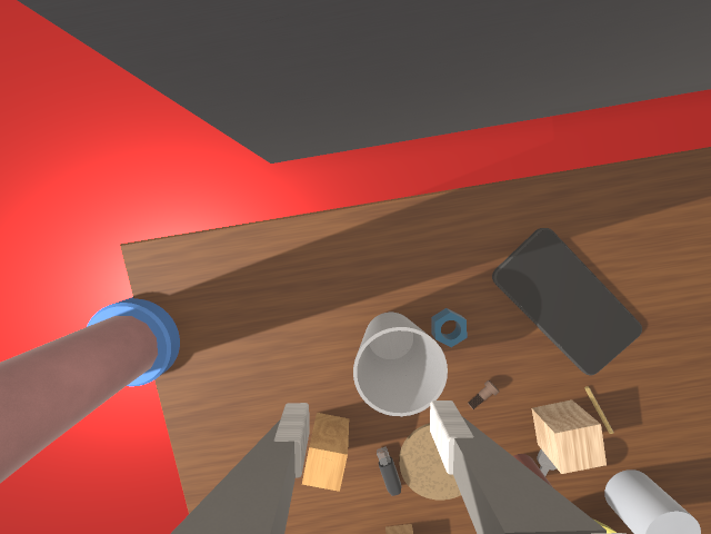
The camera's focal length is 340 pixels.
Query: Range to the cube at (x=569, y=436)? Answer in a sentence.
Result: The camera is separated from the cube at (x=569, y=436) by 32.8 cm.
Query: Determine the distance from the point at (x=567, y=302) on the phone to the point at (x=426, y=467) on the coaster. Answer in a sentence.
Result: The direct distance between the point at (x=567, y=302) on the phone and the point at (x=426, y=467) on the coaster works out to 23.6 cm.
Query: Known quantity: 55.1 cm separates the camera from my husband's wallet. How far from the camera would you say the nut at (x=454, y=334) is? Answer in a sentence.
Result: The camera is separated from the nut at (x=454, y=334) by 35.2 cm.
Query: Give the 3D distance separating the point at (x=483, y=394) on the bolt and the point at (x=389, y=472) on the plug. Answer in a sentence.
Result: The Euclidean distance from the point at (x=483, y=394) on the bolt to the point at (x=389, y=472) on the plug measures 13.3 cm.
